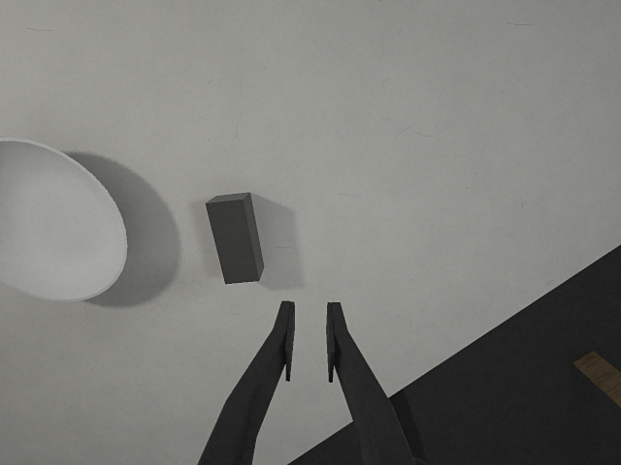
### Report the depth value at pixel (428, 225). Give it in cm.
Looks like 29.7 cm.

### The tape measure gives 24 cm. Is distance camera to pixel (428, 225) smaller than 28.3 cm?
Yes

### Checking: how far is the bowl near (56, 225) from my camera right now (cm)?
The camera is 24.1 cm from the bowl near (56, 225).

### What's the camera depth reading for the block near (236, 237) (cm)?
Depth: 22 cm.

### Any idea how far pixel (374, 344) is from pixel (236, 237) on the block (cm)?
Straight line: 17.6 cm.

